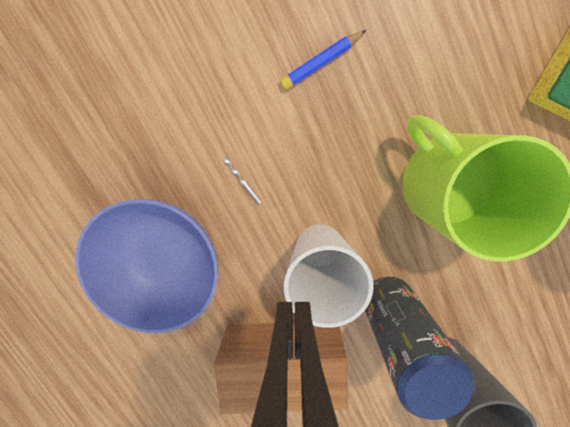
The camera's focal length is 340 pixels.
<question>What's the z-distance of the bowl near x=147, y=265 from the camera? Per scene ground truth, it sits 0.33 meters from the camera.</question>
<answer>0.33 meters.</answer>
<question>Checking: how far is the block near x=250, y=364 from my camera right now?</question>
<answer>0.287 meters.</answer>
